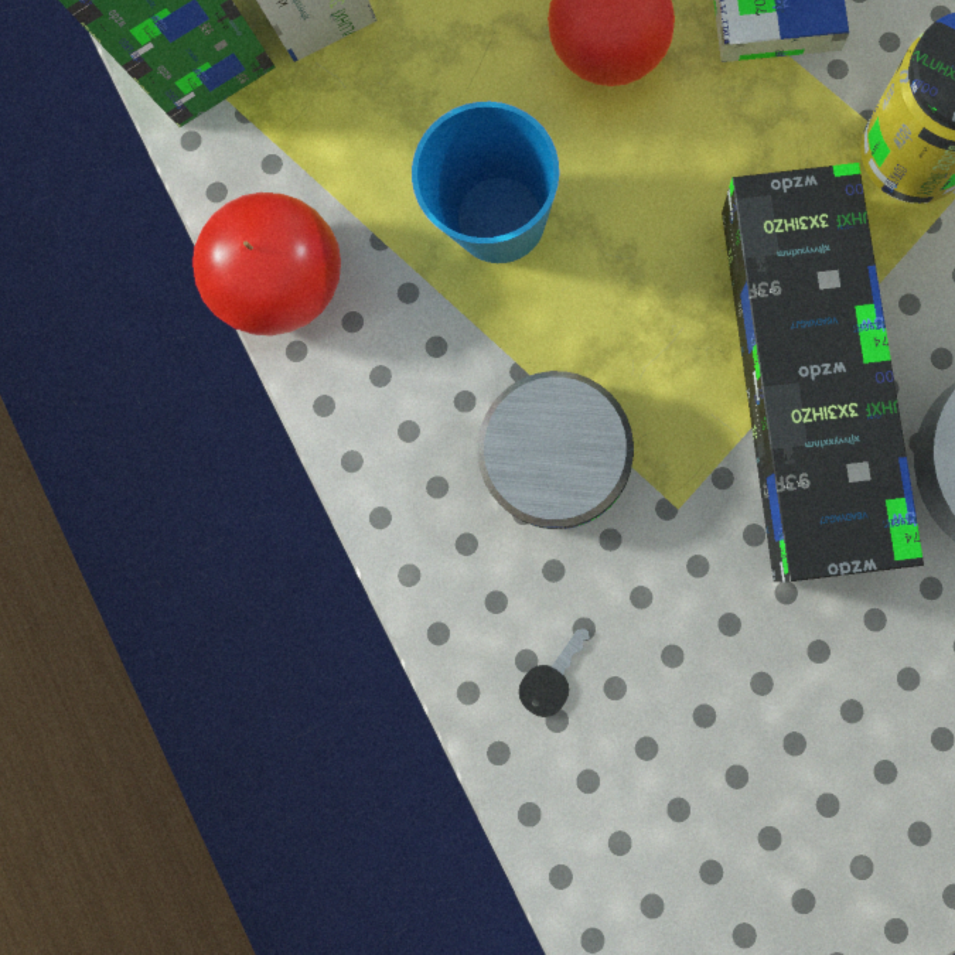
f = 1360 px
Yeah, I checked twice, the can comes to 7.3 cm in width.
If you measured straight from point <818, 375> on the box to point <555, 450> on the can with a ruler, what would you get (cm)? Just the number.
12.7
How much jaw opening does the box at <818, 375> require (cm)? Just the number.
6.6
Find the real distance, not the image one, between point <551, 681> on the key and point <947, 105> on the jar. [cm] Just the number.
32
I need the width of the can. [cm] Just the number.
7.3
